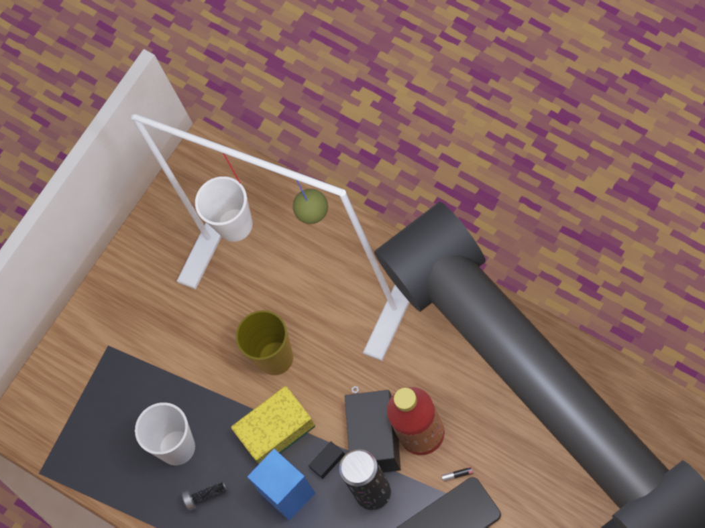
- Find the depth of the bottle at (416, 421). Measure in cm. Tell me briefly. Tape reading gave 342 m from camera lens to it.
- It looks closer to 342 centimetres, so I'd double-check that 342 m.
